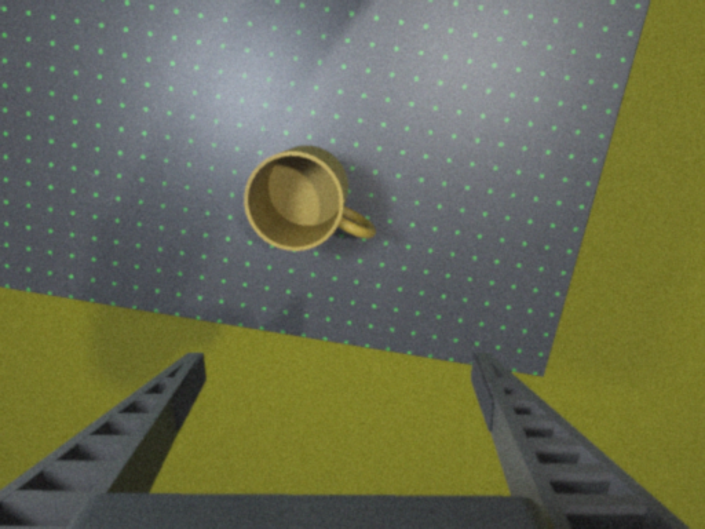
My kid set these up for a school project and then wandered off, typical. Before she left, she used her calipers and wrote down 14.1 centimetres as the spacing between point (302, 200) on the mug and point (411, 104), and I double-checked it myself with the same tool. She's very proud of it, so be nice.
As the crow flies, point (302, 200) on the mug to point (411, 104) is 14.1 centimetres.
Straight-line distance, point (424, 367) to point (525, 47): 104.3 centimetres.
